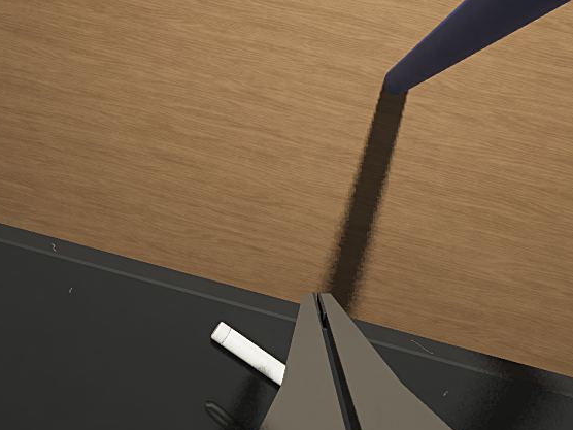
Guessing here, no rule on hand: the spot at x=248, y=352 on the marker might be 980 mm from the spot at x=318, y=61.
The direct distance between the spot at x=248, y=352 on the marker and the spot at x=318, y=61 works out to 1045 mm.
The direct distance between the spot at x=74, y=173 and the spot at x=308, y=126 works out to 960 mm.
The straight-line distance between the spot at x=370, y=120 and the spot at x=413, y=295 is 707 mm.
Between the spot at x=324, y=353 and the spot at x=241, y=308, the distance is 187 mm.
